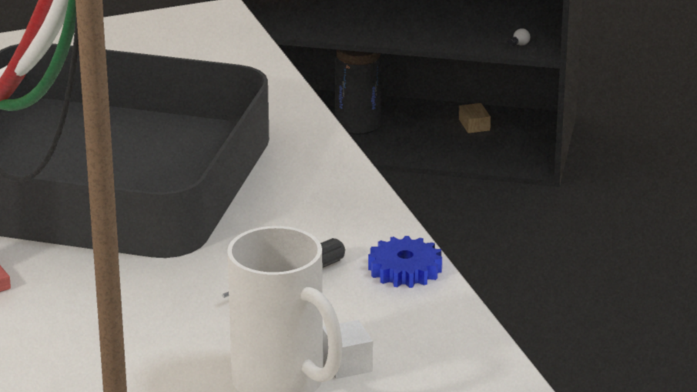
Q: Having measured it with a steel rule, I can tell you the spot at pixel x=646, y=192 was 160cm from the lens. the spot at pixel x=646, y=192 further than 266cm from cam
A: No
